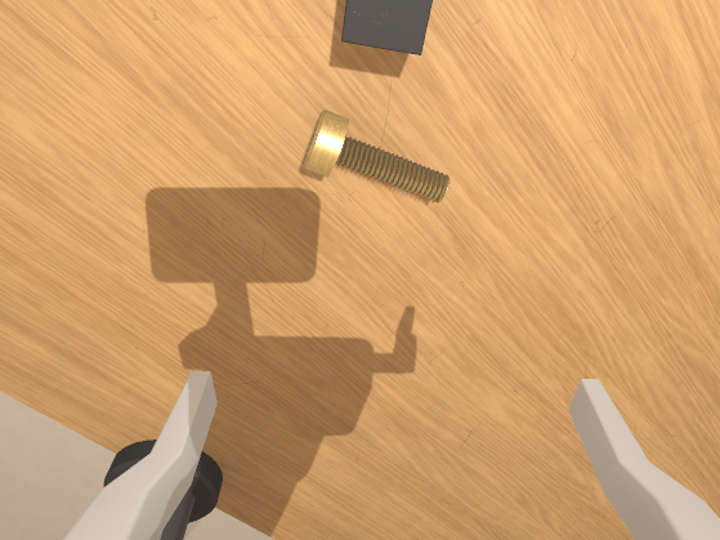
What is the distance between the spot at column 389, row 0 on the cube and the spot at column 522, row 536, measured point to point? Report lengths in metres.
0.486 meters
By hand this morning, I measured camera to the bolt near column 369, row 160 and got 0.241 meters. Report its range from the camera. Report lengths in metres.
0.241 meters
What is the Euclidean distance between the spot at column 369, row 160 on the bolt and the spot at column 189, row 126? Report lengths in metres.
0.095 meters
